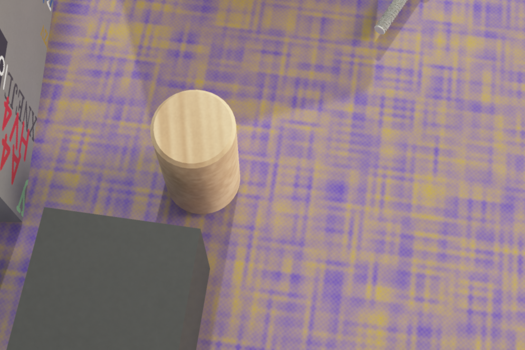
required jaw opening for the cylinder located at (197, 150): 0.021 m
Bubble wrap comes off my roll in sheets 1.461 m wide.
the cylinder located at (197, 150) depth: 0.211 m
